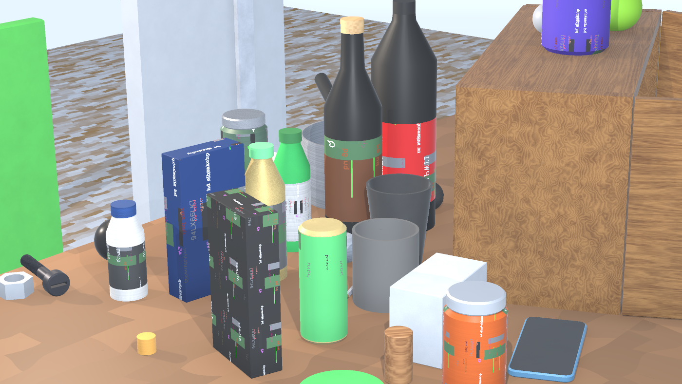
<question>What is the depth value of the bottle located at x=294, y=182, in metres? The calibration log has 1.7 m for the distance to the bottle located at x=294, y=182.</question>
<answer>The camera is 1.7 m from the bottle located at x=294, y=182.</answer>
